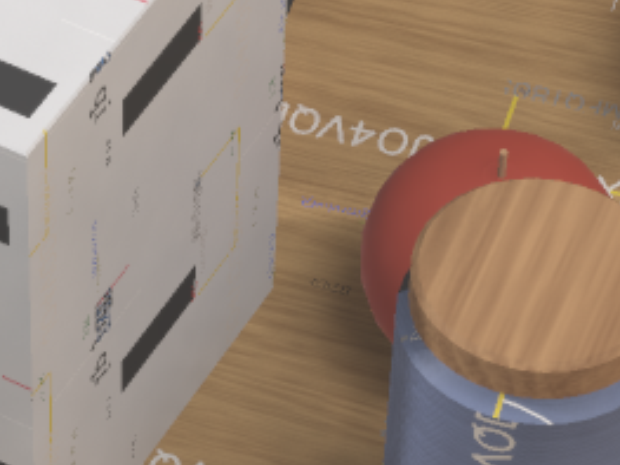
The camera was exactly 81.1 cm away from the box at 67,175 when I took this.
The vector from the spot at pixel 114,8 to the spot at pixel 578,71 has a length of 22.6 cm.
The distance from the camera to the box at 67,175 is 81.1 cm.
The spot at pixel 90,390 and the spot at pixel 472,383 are 9.7 cm apart.
